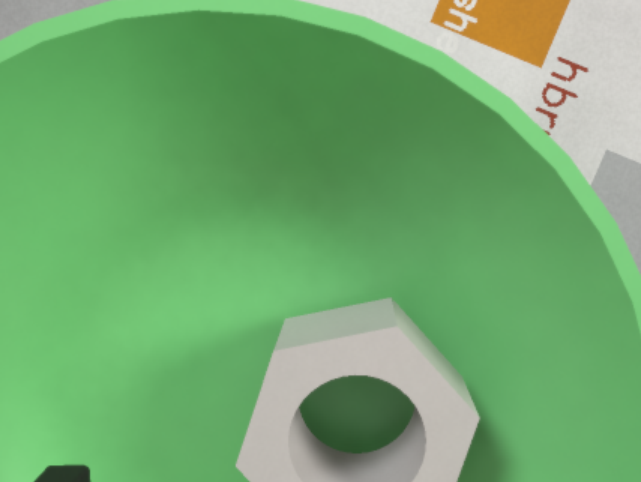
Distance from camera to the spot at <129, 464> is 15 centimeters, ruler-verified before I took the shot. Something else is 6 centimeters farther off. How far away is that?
21 centimeters
